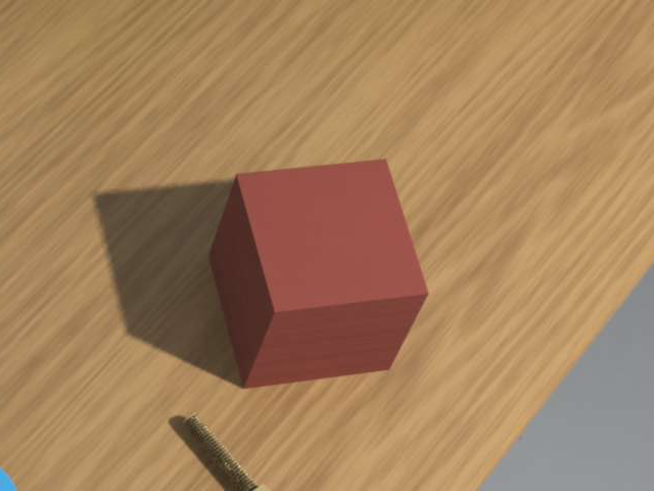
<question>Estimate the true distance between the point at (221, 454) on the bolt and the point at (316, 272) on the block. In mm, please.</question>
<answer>About 68 mm.</answer>
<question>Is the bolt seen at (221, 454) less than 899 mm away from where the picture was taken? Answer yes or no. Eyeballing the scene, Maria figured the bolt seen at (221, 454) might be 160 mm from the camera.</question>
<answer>Yes.</answer>
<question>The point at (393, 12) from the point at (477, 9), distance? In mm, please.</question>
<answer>About 34 mm, straight-line.</answer>
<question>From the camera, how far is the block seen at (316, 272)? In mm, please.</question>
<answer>Looks like 714 mm.</answer>
